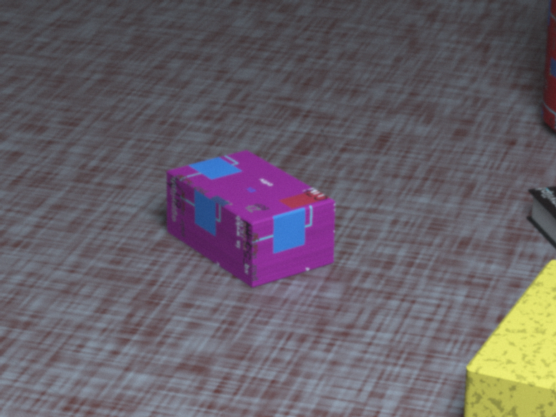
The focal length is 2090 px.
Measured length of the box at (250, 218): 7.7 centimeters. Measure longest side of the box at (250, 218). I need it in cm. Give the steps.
True span = 7.7 cm (given)
There's nothing to calculate: the length is 7.7 cm.
